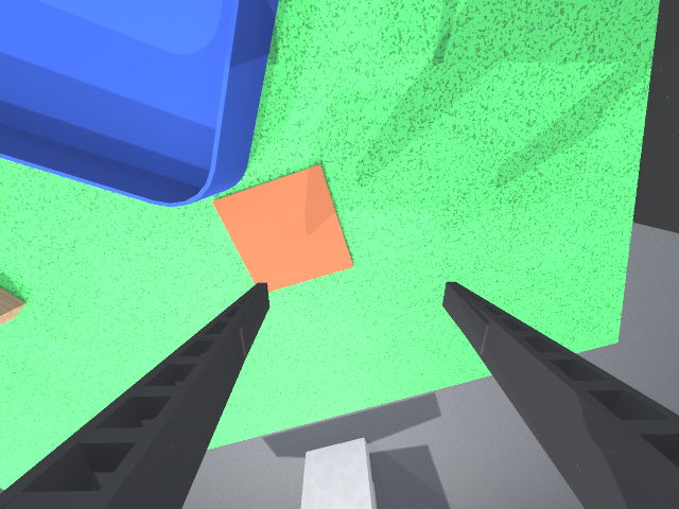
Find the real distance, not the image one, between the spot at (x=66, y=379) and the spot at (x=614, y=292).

507 millimeters

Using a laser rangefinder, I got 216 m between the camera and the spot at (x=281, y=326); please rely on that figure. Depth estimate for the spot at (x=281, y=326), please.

I think there's been a mix-up: it looks like 216 millimeters, not 216 m.

